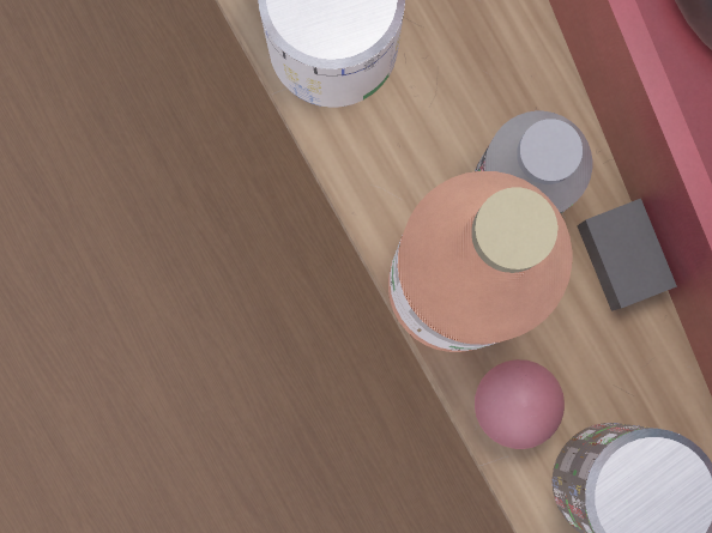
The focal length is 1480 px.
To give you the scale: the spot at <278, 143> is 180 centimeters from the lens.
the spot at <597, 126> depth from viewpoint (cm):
94.8
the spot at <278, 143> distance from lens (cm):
180
